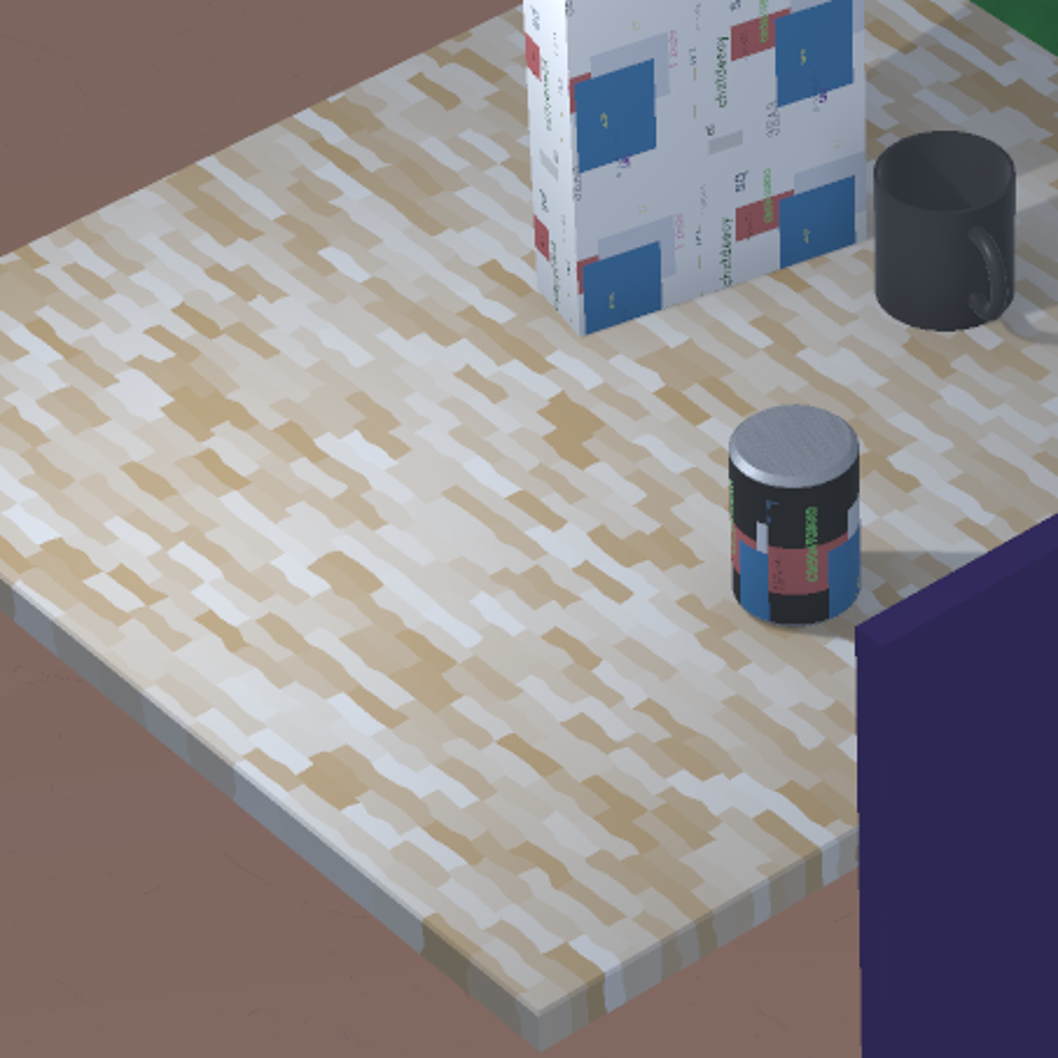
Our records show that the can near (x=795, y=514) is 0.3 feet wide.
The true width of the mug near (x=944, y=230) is 0.4 feet.
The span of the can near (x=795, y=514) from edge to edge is 0.3 feet.
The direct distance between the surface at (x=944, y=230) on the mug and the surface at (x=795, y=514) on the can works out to 1.2 feet.
